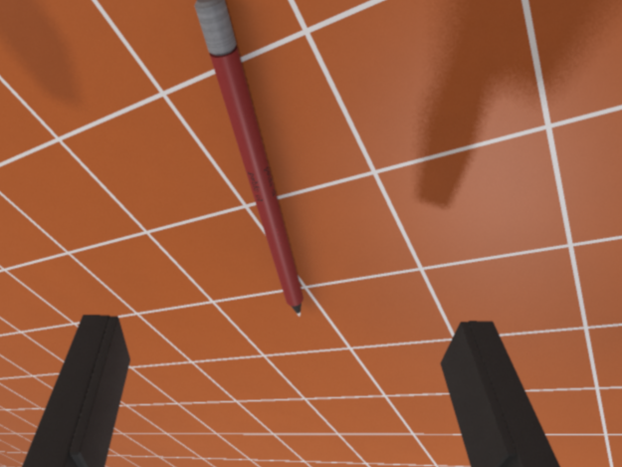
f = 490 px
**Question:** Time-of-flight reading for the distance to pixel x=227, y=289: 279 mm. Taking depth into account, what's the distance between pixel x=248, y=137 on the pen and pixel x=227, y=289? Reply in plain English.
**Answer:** 119 mm

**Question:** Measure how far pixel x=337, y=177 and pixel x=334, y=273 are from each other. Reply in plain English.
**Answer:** It comes to 64 mm.

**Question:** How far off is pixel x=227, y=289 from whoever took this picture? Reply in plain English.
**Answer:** It's 279 mm away.

